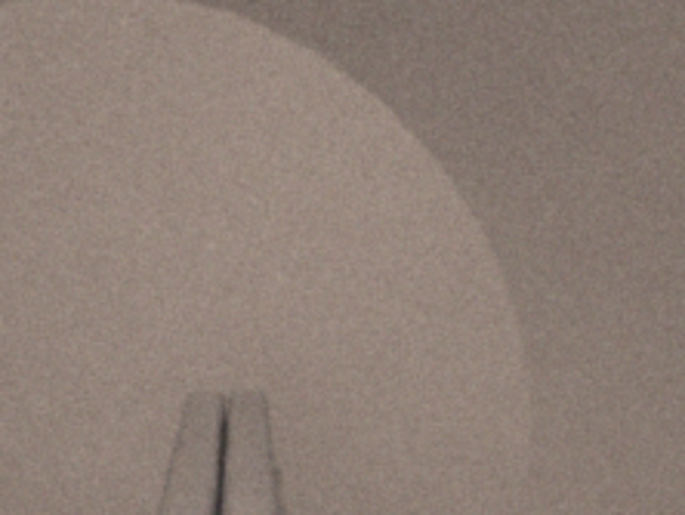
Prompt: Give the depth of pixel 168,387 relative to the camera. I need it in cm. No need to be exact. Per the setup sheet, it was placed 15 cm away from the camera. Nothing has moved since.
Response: 15 cm.

